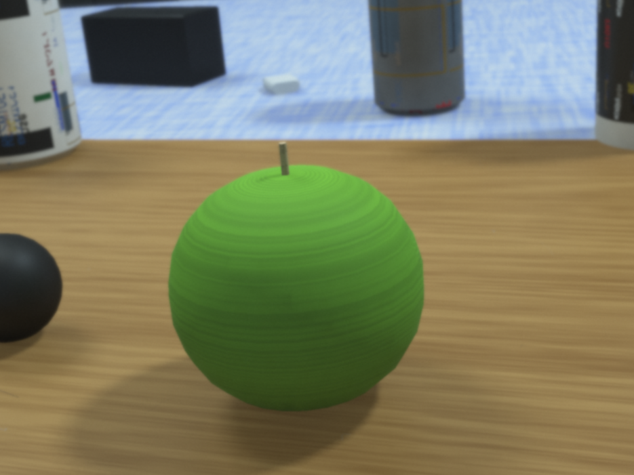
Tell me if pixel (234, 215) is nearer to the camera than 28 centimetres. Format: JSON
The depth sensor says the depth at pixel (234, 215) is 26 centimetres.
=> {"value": true}
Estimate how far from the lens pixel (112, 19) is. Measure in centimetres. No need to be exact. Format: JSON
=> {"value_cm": 75}
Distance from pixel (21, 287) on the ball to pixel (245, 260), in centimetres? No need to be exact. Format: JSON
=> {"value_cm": 11}
